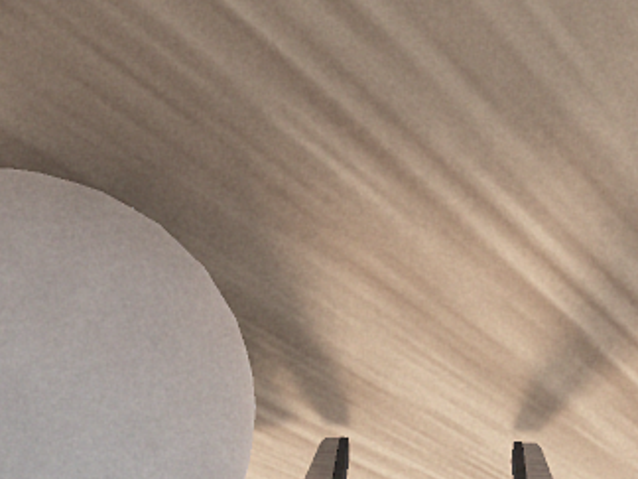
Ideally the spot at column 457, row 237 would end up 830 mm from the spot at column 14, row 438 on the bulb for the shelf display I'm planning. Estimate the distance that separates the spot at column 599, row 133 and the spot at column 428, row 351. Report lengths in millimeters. Looks like 44 mm.
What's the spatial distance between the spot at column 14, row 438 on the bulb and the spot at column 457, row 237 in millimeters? Somewhere around 49 mm.
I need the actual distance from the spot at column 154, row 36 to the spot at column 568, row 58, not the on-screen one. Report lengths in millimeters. Roughly 36 mm.
